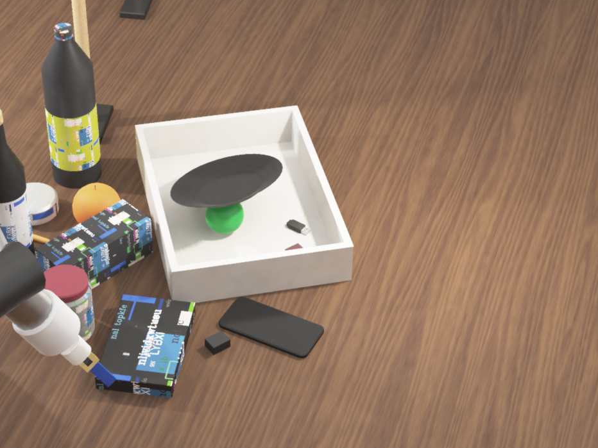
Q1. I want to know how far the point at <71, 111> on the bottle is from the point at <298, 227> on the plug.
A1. About 0.44 meters

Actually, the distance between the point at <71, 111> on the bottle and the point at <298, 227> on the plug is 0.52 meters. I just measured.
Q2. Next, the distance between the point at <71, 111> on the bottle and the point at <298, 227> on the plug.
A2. 0.52 meters

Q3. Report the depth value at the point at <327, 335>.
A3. About 2.75 meters

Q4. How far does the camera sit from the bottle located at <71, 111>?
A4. About 2.94 meters

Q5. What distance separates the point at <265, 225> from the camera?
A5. About 2.99 meters

